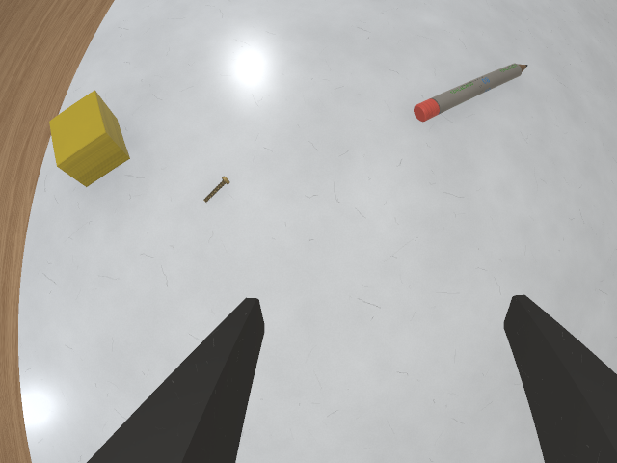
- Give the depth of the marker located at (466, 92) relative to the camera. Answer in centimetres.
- 21.2 cm.
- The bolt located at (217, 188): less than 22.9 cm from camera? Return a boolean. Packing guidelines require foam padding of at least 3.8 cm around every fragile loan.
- True.
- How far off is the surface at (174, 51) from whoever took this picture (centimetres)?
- 21.9 cm.
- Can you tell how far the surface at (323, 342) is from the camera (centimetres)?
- 18.1 cm.
